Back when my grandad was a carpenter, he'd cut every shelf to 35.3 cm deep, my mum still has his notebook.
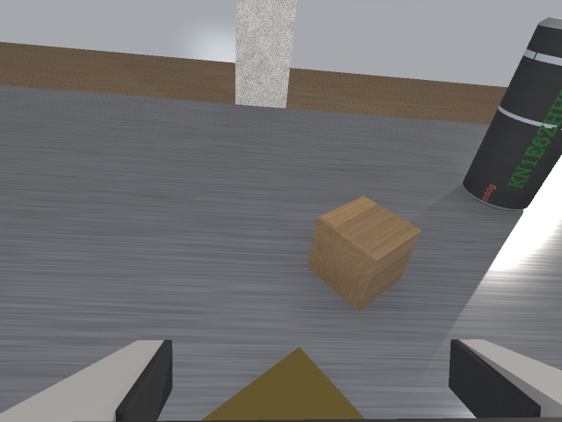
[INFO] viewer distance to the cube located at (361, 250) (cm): 15.7
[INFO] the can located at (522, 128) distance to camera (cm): 23.4
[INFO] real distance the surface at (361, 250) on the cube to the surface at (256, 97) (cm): 204.6
